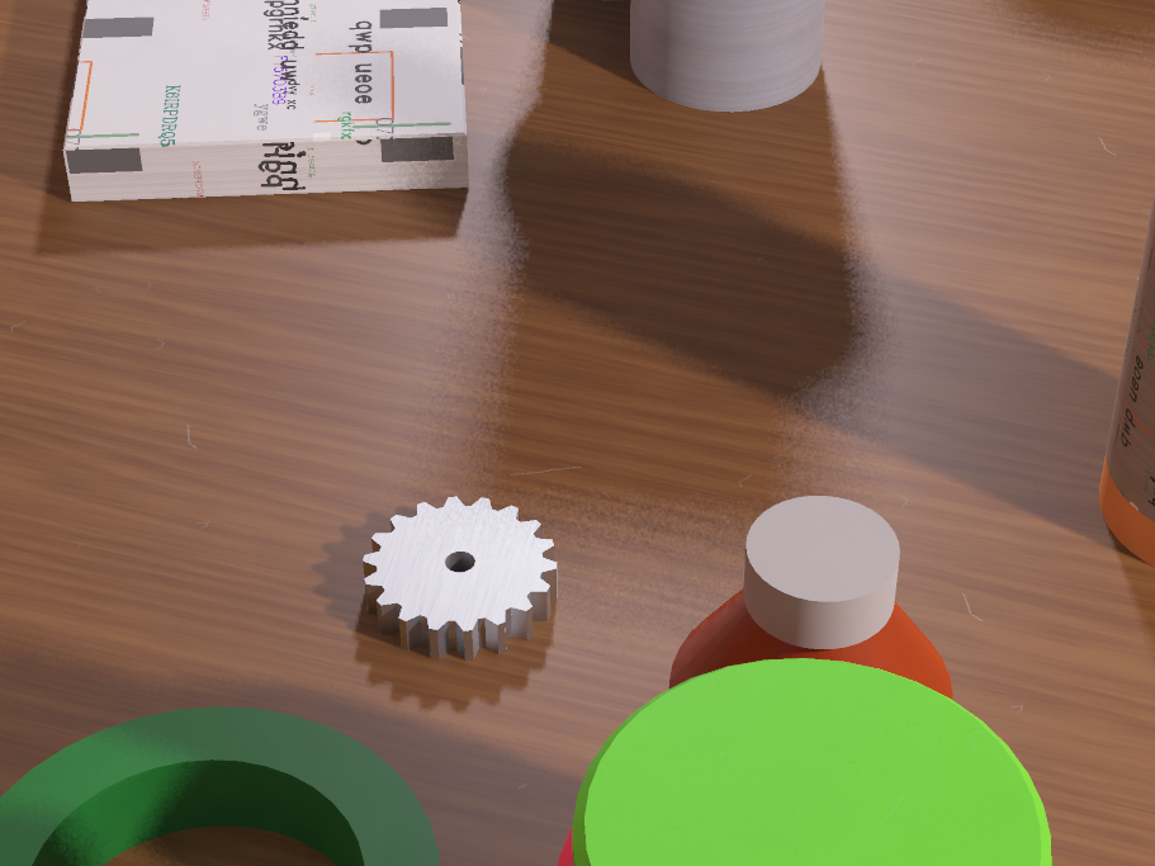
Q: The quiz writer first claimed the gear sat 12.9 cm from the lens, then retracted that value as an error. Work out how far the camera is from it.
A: about 64.3 cm
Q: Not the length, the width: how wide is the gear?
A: about 5 cm
